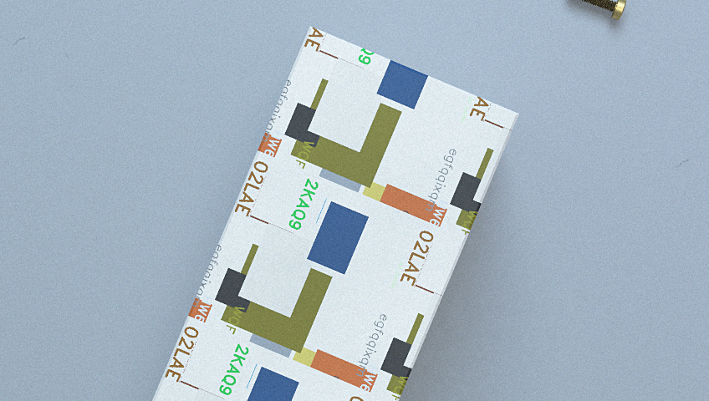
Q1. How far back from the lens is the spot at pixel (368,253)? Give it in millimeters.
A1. Depth: 575 millimeters.

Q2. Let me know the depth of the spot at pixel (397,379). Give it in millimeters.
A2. Around 575 millimeters.

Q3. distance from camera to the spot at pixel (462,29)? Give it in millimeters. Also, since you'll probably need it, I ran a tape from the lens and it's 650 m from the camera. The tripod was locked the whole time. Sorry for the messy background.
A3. It looks closer to 654 millimeters, so I'd double-check that 650 m.

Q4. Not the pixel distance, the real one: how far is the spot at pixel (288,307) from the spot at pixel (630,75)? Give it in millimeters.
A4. 155 millimeters

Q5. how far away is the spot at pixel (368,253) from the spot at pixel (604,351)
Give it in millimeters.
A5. About 116 millimeters.

